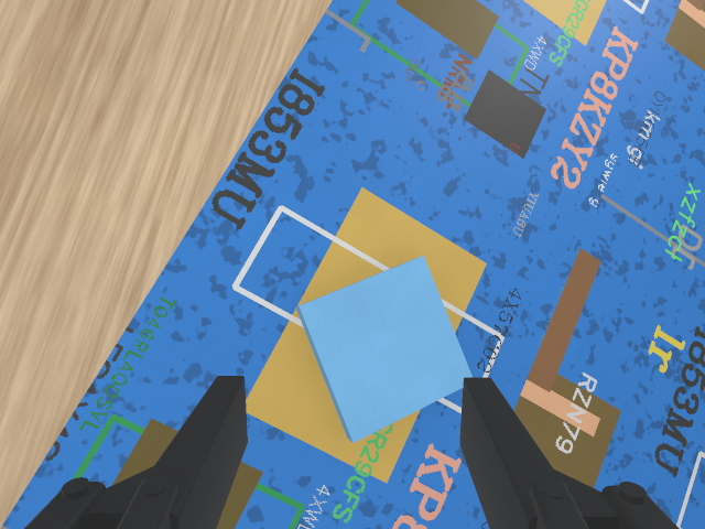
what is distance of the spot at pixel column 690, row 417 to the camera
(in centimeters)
25.5
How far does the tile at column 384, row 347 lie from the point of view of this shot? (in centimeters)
20.8
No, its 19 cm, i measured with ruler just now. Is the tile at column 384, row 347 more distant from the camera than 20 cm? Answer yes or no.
no
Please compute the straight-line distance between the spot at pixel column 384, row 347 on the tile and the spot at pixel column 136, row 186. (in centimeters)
11.1
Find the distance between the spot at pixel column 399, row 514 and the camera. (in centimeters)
19.2
